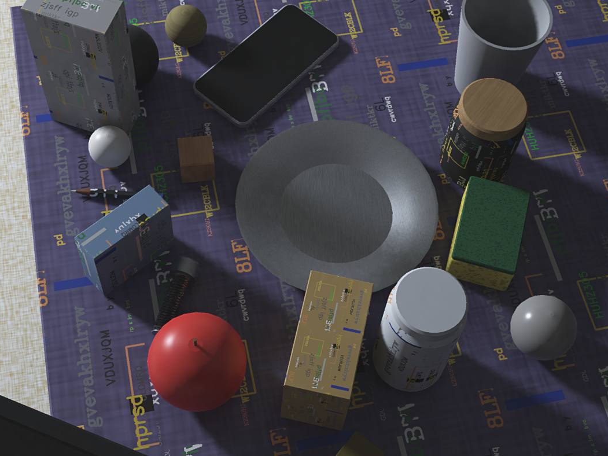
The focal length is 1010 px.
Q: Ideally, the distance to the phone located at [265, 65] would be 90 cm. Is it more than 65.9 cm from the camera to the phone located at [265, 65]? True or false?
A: True.
